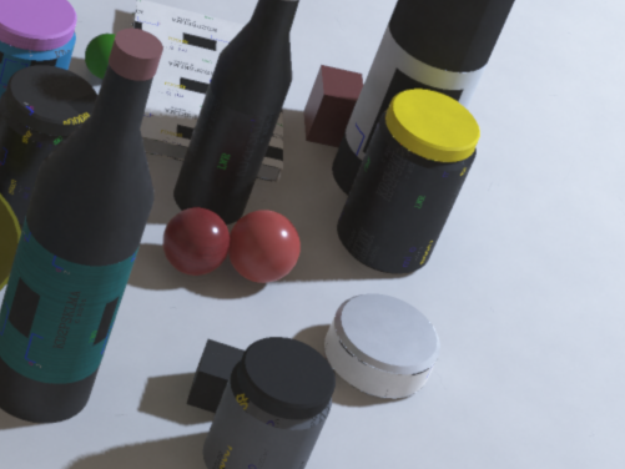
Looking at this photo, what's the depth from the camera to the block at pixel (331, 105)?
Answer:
Approximately 1.604 metres
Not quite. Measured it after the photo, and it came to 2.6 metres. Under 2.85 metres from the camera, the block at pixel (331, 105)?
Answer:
Yes
